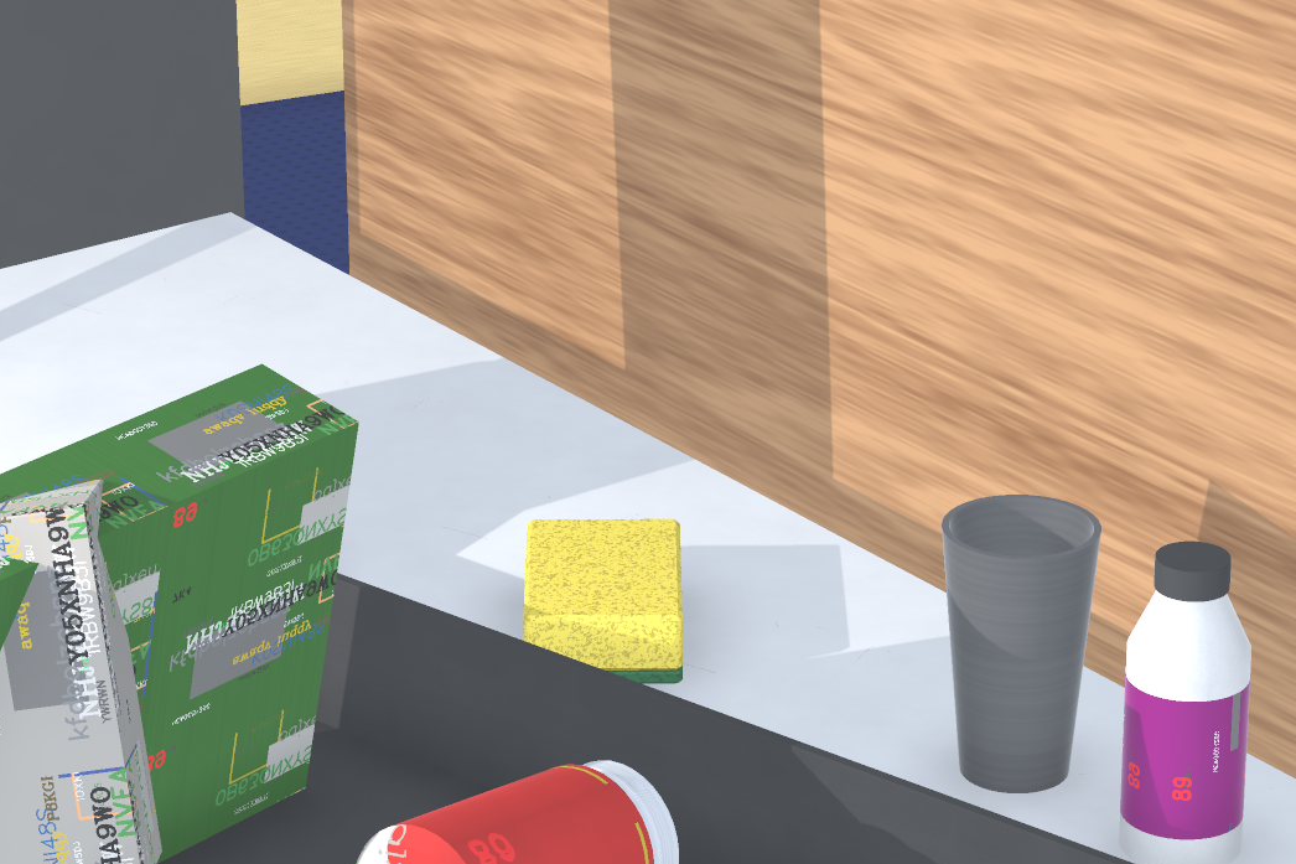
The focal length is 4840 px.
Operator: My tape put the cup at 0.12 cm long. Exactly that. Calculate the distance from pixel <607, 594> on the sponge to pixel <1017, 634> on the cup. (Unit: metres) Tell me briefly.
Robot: About 0.22 m apart.
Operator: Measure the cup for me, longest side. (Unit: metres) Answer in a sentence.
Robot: I think there's been a mix-up: it looks like 0.12 m, not 0.12 cm.
